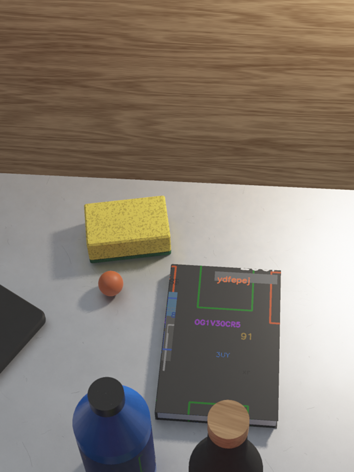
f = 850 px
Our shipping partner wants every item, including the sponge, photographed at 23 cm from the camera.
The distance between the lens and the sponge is 95 cm.
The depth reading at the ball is 92 cm.
